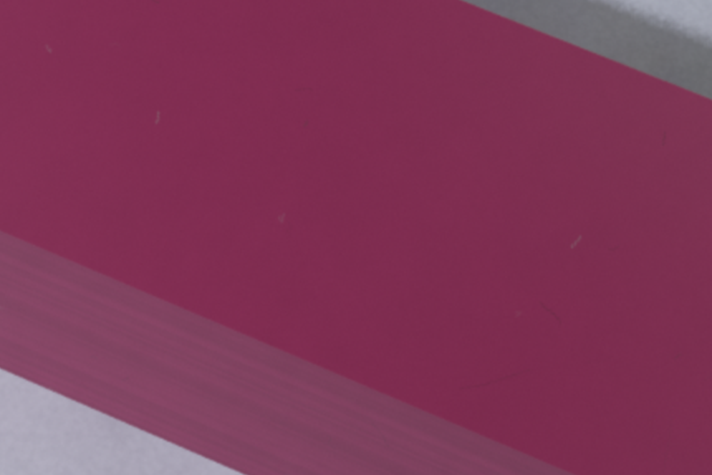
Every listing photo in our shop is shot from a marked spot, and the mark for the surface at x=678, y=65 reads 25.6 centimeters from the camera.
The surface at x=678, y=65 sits 25.6 centimeters from the camera.
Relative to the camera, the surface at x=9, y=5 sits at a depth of 21.7 centimeters.
